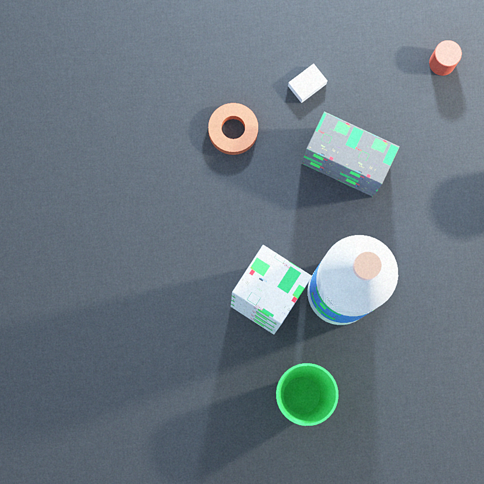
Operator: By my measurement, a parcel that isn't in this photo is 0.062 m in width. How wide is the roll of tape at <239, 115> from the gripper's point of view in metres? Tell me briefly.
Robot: About 0.07 m across.
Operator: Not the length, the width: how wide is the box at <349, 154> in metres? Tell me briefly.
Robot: 0.11 m wide.
